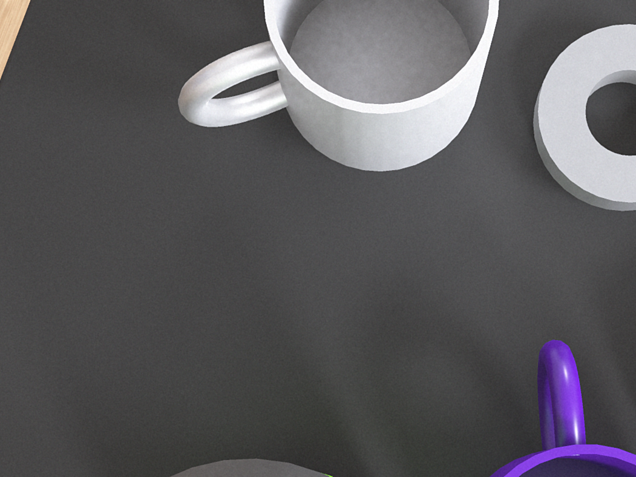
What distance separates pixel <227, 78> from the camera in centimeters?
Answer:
57 centimetres
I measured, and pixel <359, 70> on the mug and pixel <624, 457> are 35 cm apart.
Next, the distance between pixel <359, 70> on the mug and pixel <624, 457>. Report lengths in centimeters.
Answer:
35 centimetres
